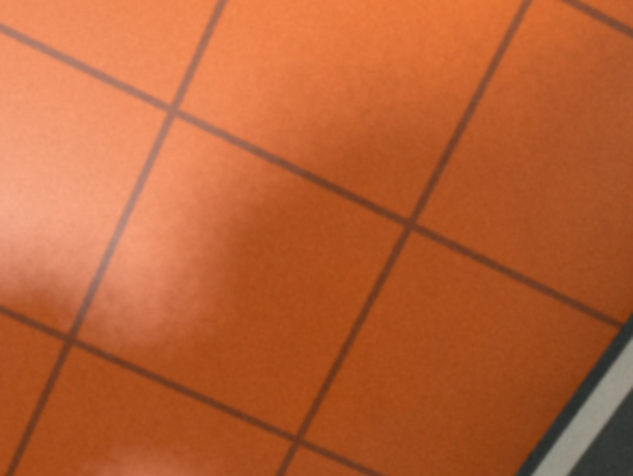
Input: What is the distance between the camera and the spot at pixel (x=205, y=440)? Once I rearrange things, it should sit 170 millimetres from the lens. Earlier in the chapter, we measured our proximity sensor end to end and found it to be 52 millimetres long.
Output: About 145 millimetres
